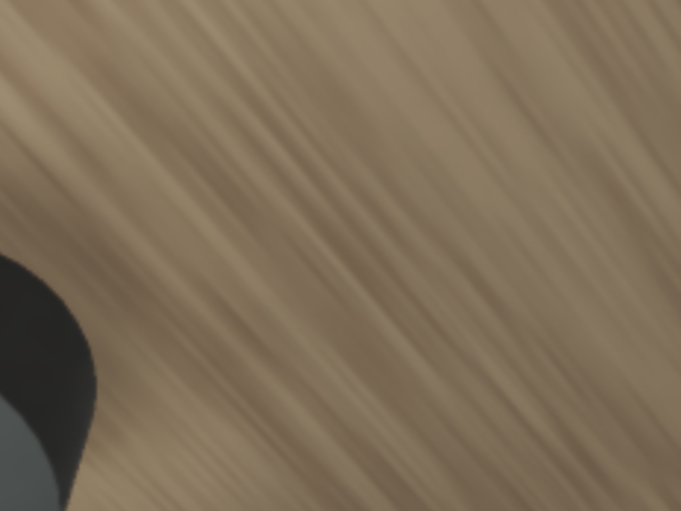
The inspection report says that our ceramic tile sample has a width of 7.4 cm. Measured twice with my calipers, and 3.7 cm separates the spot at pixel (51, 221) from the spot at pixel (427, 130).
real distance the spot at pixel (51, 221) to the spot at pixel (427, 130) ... 3.7 cm
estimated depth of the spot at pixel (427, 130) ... 12.5 cm
